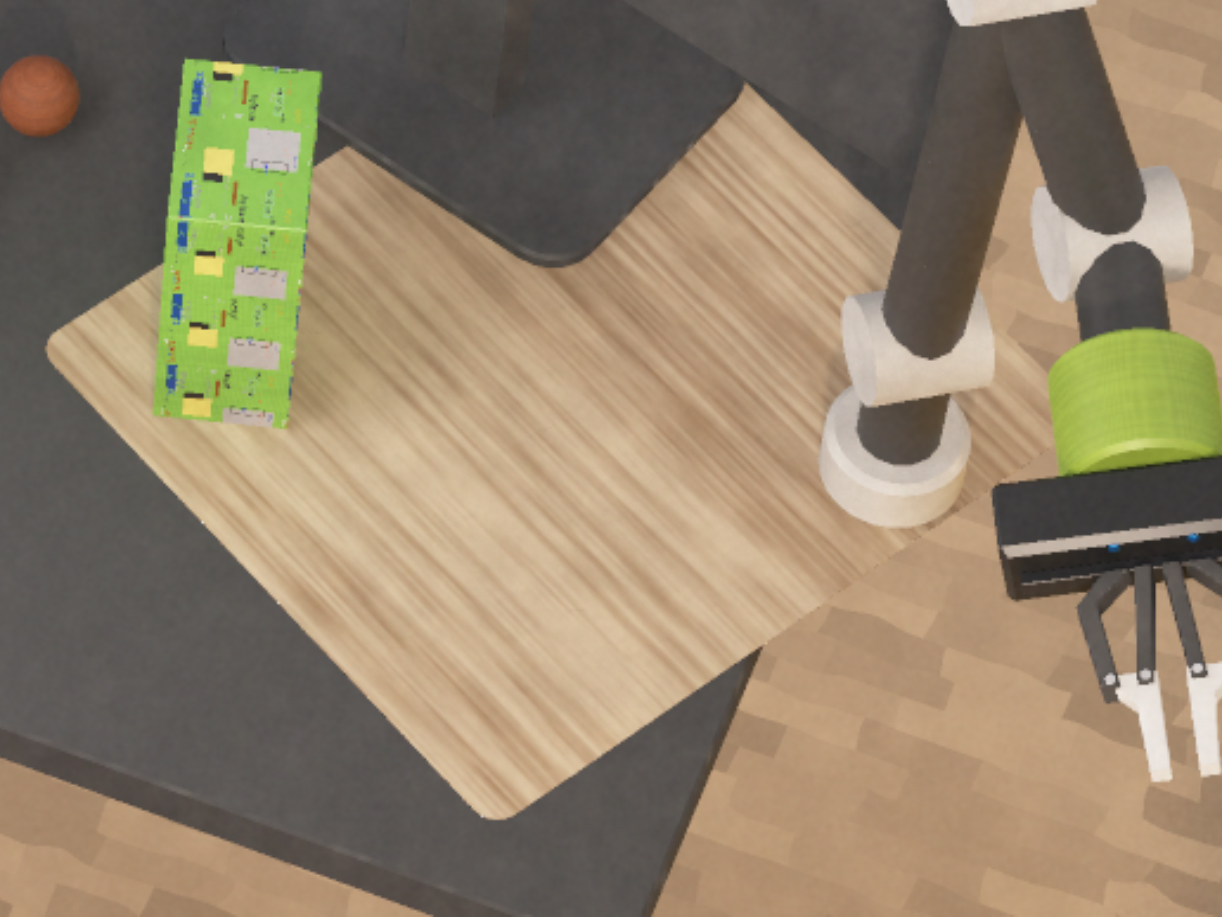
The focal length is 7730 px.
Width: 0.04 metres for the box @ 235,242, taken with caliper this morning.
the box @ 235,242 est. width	0.04 metres
